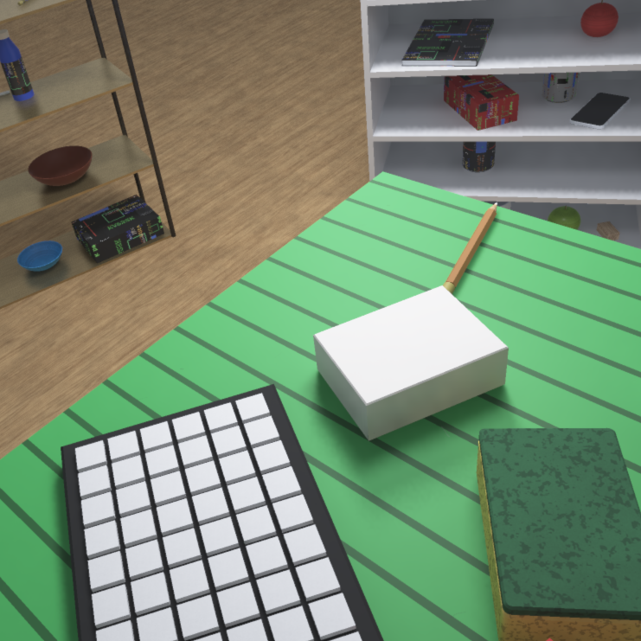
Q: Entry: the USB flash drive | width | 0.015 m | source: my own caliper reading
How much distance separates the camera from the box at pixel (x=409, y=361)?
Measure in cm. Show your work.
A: Real size ≈ 9.4 cm
Edges: (333, 391), (486, 327)
Size in pixels = √((486 - 333)² + (391 - 327)²) = 166 px
Focal length ≈ 760 px
Distance from the camera = focal length × real size / size in pixels = 760 × 9.4 / 166 = 43.0 cm
